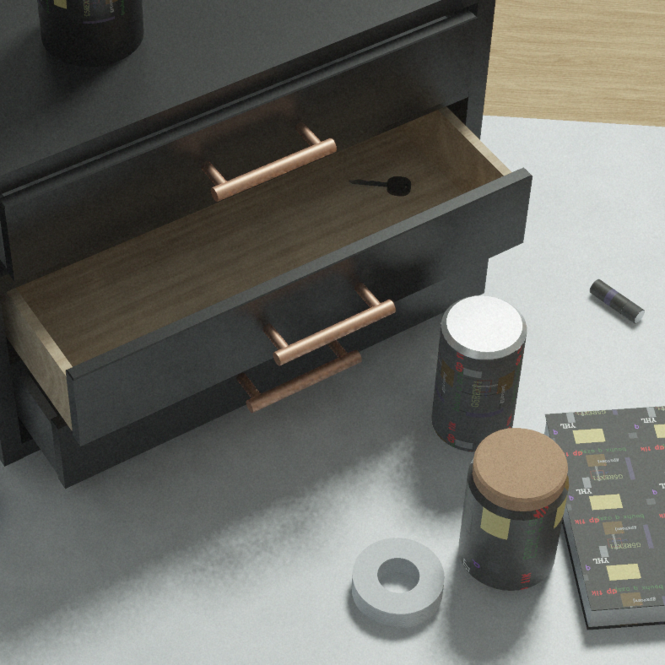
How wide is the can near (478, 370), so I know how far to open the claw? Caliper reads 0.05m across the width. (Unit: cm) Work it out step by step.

True size ≈ 5.0 cm (from the question)
No estimate is needed, so the answer is 5.0 cm.
